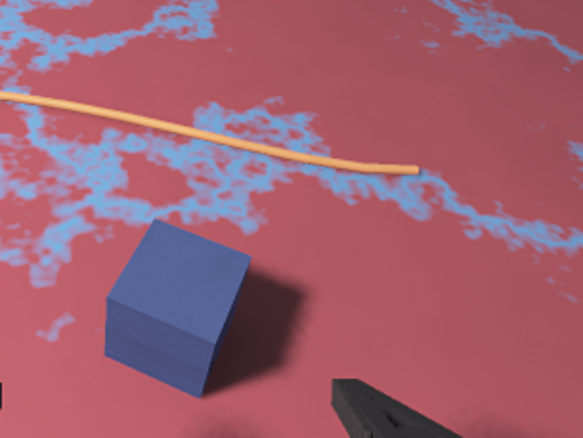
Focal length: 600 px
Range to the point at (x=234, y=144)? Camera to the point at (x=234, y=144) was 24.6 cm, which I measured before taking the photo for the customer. 24.6 cm
